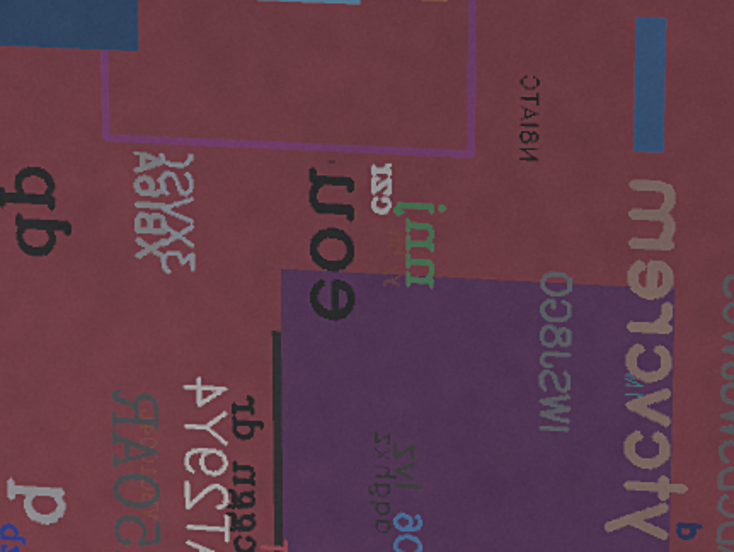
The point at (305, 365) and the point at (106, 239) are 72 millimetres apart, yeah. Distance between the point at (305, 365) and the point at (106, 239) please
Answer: 72 millimetres
